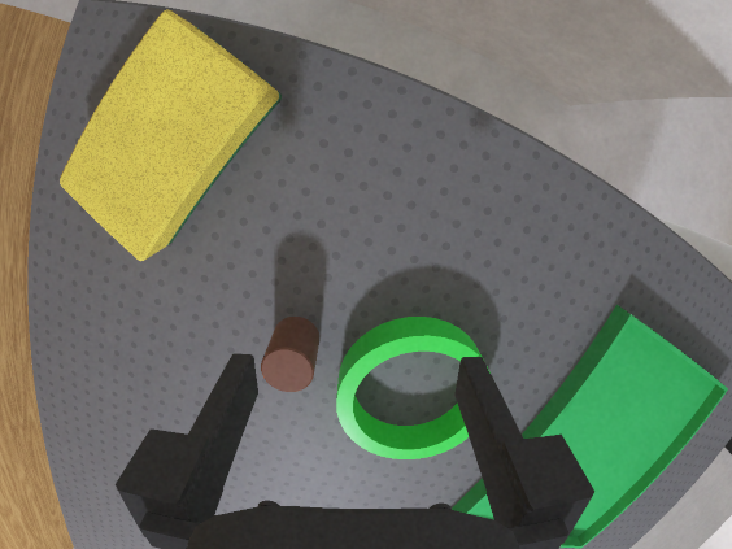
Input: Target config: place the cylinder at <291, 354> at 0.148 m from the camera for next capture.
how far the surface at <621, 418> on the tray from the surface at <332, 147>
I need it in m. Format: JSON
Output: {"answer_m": 0.306}
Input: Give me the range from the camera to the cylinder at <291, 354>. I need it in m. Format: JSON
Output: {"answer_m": 0.191}
